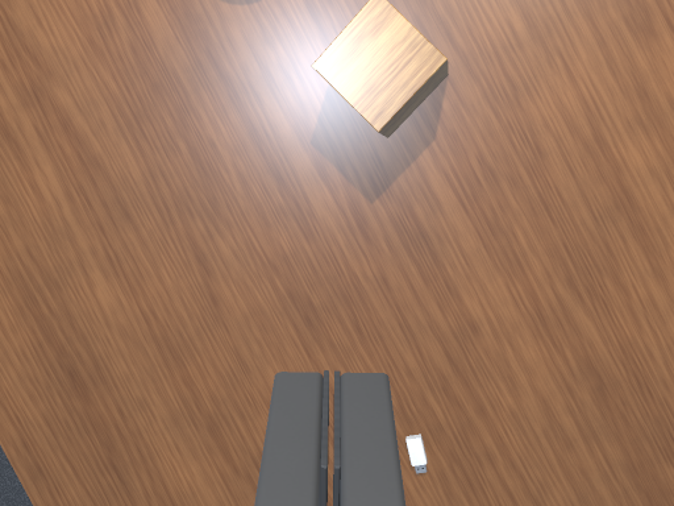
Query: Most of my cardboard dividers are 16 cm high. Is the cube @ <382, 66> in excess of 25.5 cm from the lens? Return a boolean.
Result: True
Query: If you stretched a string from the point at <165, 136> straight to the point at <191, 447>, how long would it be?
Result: Approximately 24.6 cm
